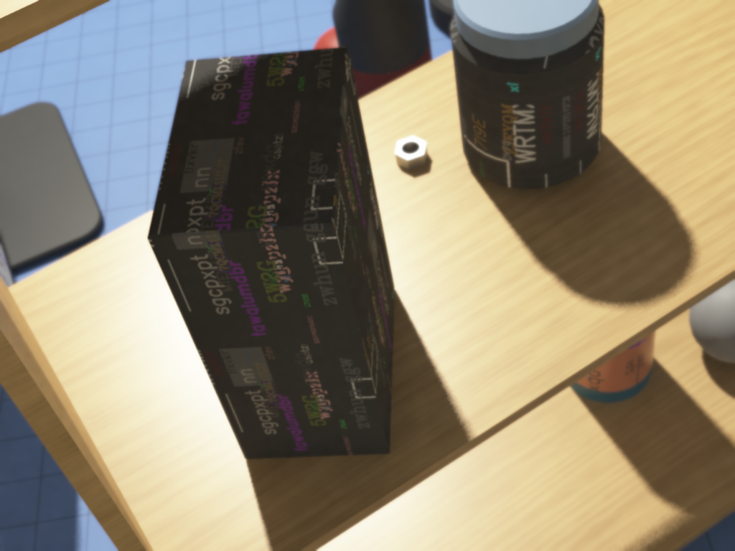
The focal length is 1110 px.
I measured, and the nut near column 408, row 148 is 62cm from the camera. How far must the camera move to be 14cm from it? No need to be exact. 48cm
